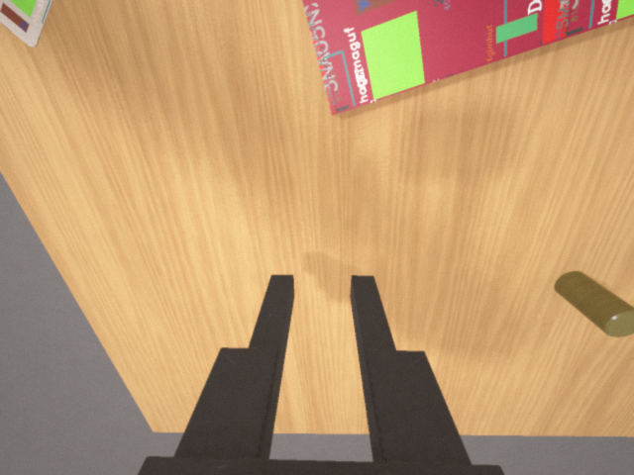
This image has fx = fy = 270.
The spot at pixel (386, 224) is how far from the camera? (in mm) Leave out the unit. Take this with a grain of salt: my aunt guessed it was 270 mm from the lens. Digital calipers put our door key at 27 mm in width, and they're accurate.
201
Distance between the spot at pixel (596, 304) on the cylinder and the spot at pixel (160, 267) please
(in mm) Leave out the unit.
326
